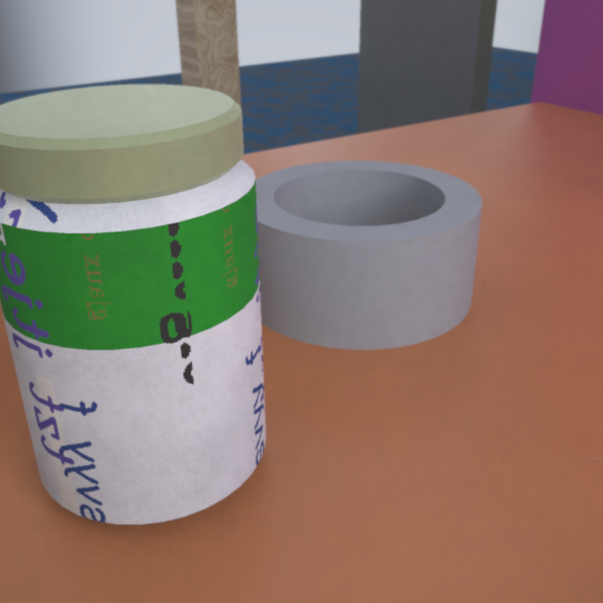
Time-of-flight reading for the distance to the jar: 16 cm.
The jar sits 16 cm from the camera.
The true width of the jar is 6.7 cm.
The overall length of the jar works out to 12.2 cm.
